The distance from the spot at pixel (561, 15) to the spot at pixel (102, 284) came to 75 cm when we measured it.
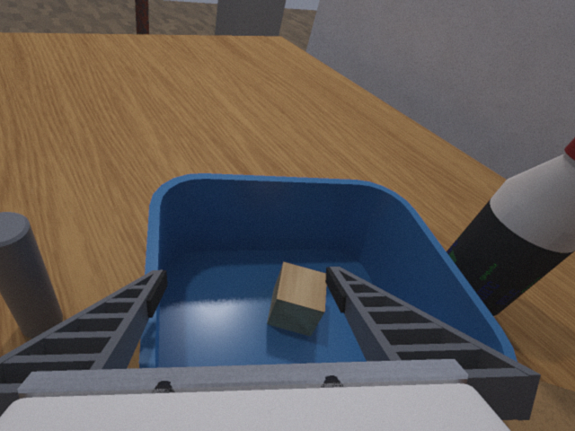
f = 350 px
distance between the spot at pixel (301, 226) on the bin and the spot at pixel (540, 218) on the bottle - 17.8 cm
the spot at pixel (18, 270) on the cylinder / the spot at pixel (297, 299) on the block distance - 18 cm
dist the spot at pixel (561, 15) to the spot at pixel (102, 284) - 75 cm
